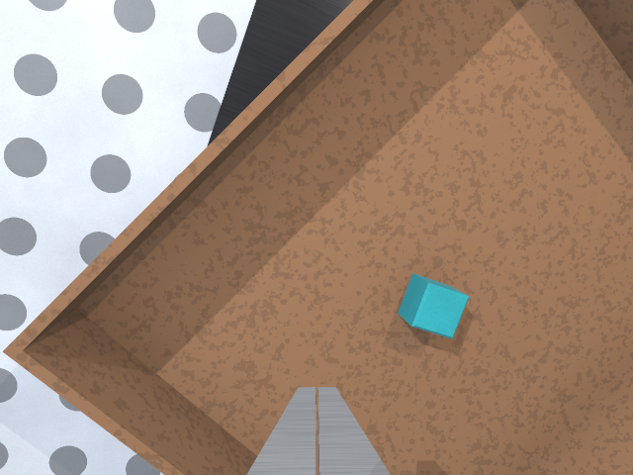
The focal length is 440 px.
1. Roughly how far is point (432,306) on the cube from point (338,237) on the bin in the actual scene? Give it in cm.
~6cm
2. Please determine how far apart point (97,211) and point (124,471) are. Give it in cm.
~14.3cm
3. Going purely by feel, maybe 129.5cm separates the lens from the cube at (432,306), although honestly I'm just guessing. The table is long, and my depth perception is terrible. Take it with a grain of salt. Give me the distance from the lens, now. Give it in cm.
~22.2cm
